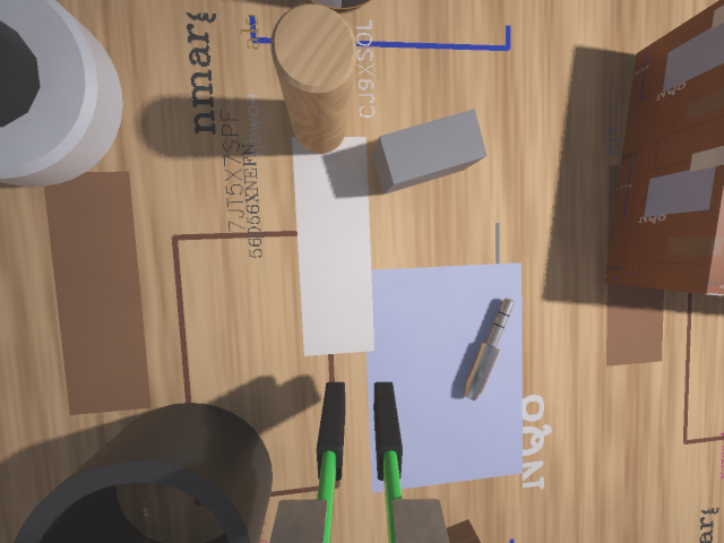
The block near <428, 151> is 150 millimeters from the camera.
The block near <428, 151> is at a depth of 150 millimeters.
